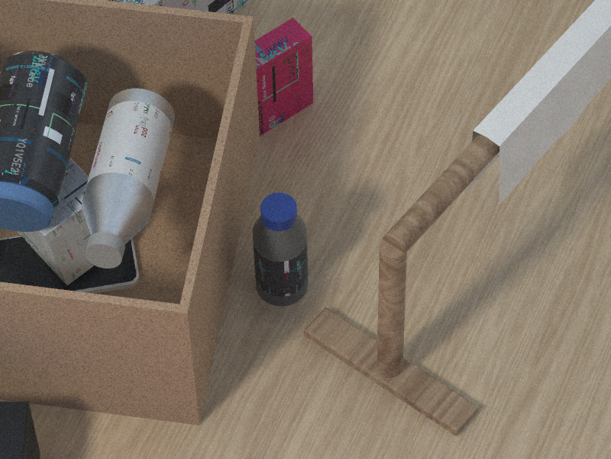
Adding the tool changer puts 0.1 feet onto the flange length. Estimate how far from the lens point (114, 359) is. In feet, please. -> 6
